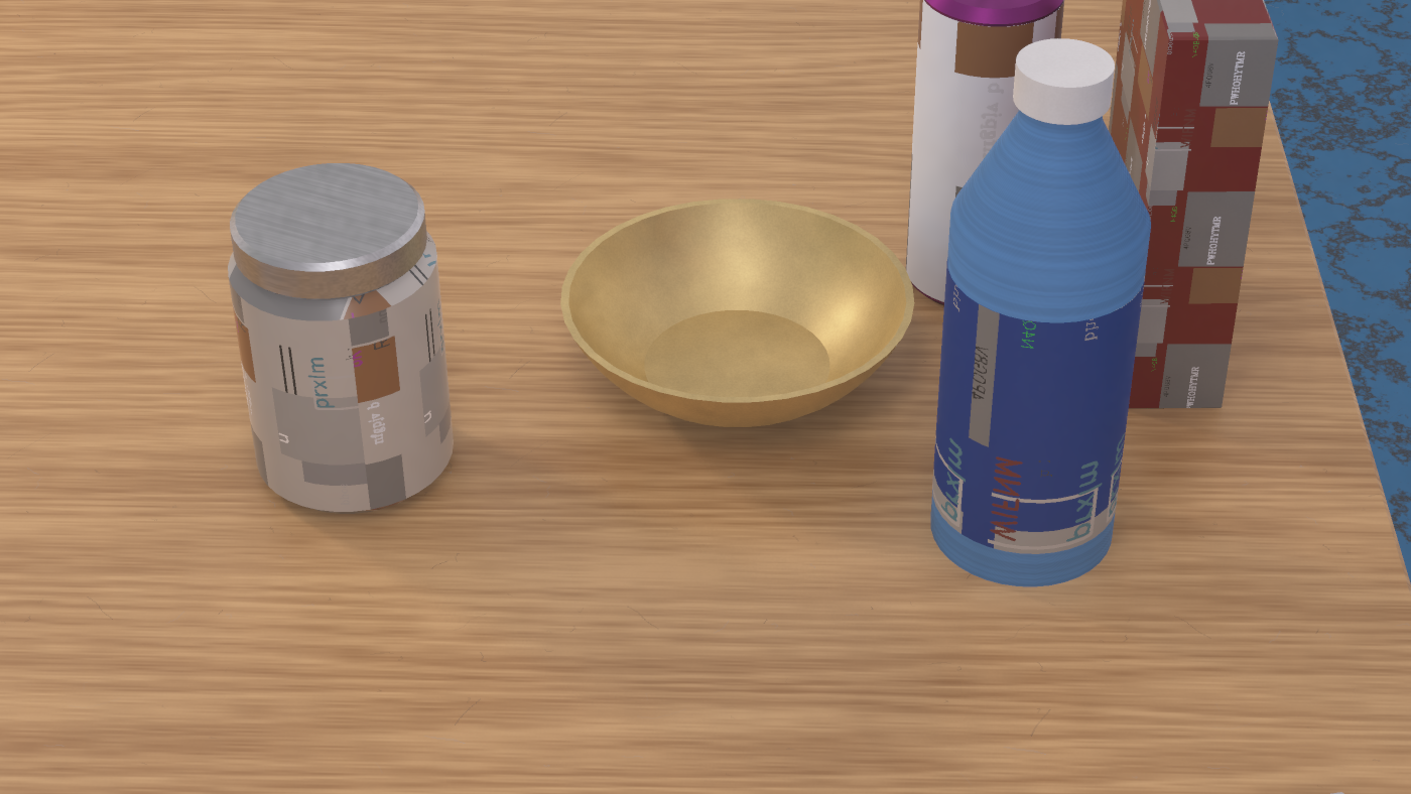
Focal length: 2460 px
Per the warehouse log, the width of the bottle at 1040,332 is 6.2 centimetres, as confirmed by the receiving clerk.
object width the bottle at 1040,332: 6.2 centimetres
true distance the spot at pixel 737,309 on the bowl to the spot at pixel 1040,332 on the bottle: 21 centimetres
